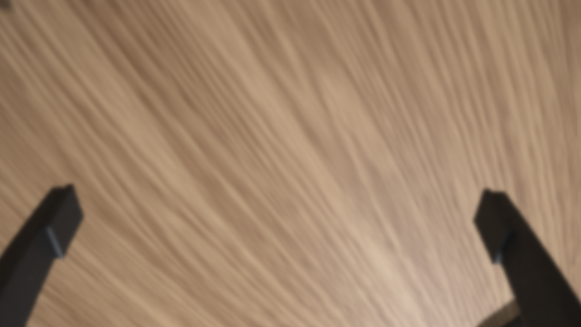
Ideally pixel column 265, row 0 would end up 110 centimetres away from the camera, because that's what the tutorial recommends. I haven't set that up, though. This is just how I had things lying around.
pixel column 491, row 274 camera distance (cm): 17
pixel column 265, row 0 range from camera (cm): 11
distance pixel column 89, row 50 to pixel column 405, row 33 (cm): 9
